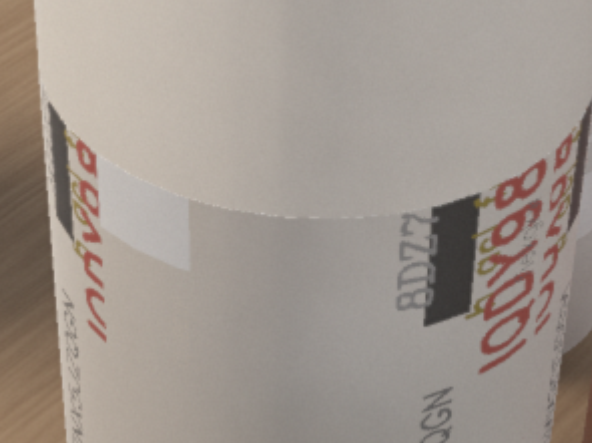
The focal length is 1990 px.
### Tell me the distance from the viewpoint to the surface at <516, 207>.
It's about 292 millimeters away.

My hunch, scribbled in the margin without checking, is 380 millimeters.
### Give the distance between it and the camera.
About 292 millimeters from the camera.

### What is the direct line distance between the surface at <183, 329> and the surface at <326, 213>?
About 34 millimeters.

